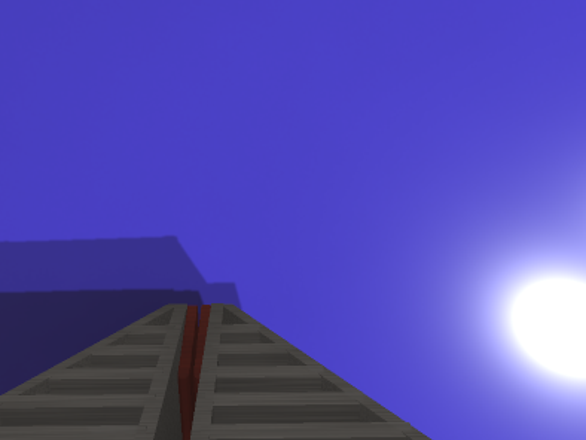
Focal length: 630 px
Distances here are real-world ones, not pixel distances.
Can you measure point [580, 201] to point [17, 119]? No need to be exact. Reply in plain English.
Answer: roughly 11 cm
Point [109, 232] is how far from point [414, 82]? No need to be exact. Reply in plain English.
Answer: approx 7 cm
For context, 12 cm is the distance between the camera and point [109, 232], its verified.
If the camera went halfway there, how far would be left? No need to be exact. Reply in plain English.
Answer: Going by the figure you gave, it's 6 cm.
